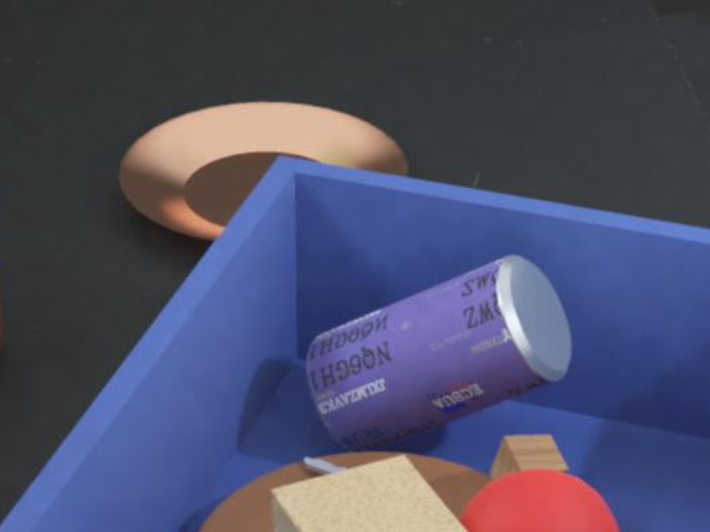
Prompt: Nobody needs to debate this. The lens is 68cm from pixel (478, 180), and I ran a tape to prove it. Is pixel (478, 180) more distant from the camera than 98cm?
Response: no

